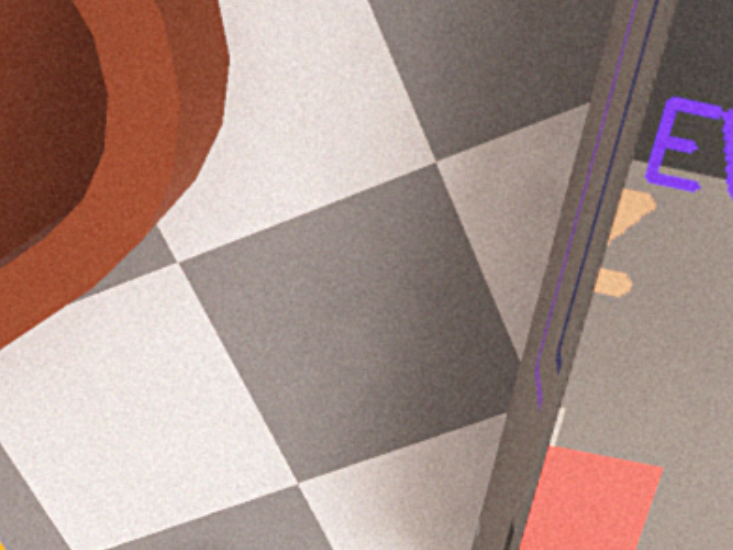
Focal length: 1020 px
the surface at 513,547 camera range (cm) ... 12
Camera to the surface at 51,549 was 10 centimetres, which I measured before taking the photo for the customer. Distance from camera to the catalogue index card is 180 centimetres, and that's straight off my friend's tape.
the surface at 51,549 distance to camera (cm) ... 10
